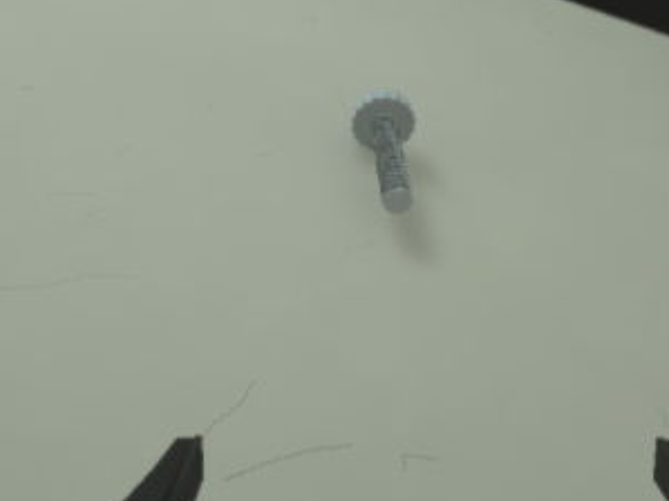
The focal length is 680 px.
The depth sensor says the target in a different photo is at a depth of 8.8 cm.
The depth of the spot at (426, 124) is 27.6 cm.
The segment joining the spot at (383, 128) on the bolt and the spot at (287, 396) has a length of 10.7 cm.
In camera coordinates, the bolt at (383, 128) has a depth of 23.6 cm.
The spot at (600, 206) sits 25.4 cm from the camera.
